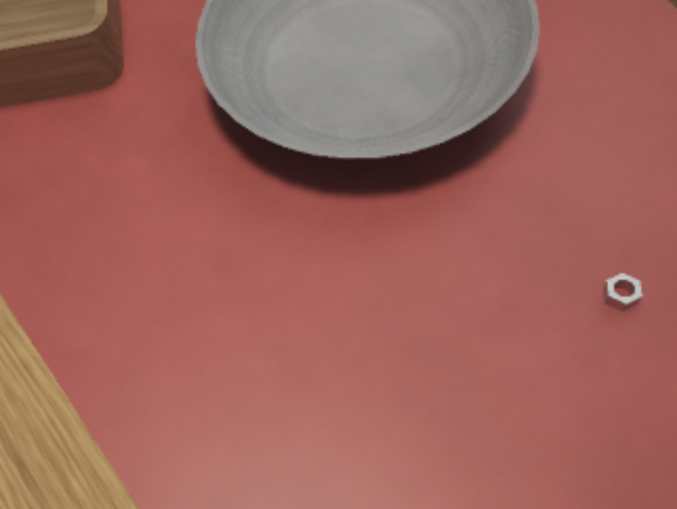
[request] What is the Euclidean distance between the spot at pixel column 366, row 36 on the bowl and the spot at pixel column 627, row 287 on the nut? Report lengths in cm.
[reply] 18.4 cm
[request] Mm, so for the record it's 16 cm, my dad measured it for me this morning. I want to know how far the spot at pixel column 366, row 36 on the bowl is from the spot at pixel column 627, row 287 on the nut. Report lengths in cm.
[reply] 16 cm
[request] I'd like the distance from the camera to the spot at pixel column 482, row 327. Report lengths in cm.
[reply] 32.3 cm
